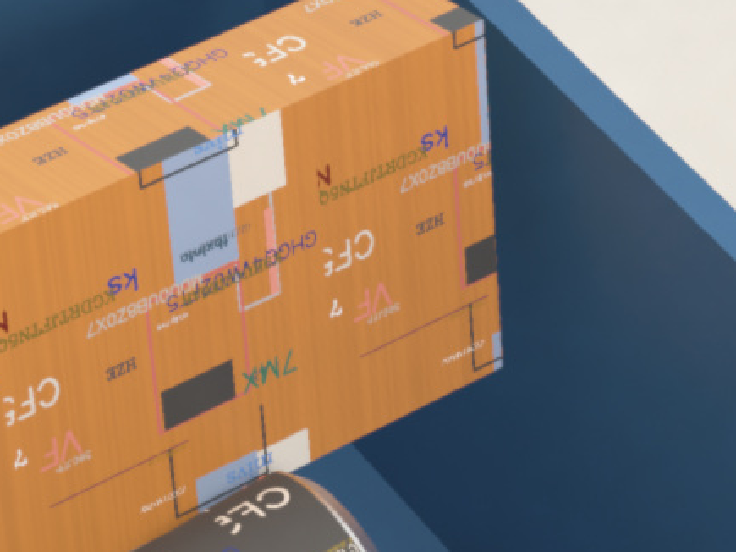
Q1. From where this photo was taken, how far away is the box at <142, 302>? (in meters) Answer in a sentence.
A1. The box at <142, 302> has a depth from the camera of 0.953 m.

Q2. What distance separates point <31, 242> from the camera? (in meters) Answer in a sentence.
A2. Point <31, 242> has a depth from the camera of 0.924 m.

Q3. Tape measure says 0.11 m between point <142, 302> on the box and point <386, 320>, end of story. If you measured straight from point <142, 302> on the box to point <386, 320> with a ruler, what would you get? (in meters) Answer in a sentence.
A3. The vector from point <142, 302> on the box to point <386, 320> has a length of 0.11 m.

